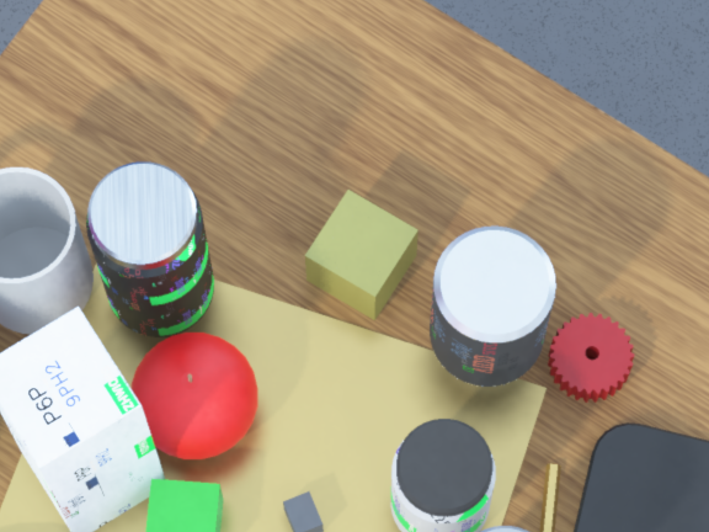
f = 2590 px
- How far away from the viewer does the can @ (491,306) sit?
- 1.56m.
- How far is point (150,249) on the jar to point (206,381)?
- 0.1m.
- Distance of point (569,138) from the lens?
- 1.71m.
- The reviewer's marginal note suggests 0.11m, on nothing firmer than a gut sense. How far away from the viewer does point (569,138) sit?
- 1.71m.
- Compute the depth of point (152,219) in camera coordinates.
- 1.53m.
